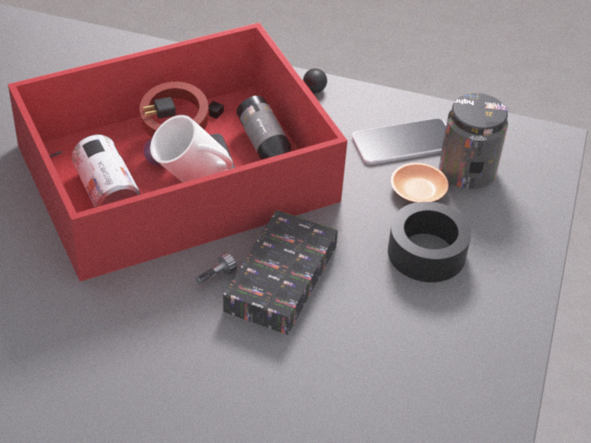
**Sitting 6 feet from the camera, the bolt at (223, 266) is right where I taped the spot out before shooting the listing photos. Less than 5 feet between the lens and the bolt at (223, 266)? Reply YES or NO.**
NO.

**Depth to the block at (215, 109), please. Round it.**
7 feet.

